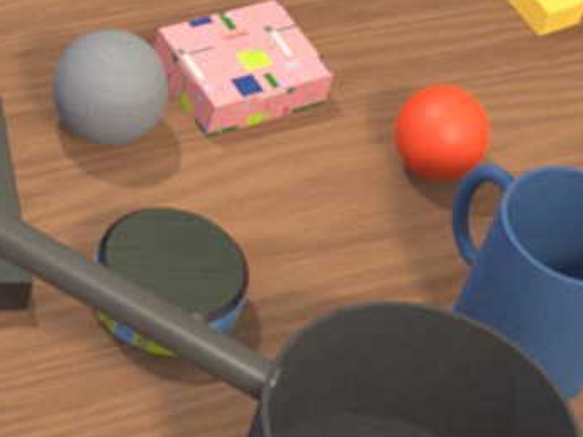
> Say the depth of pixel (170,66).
155 centimeters
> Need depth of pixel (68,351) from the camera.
140 centimeters
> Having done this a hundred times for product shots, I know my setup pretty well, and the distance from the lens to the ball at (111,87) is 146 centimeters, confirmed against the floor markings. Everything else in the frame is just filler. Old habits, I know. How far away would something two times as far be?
292 centimeters
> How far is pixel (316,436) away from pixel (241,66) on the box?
26 centimeters
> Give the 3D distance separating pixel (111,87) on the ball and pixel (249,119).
11 centimeters
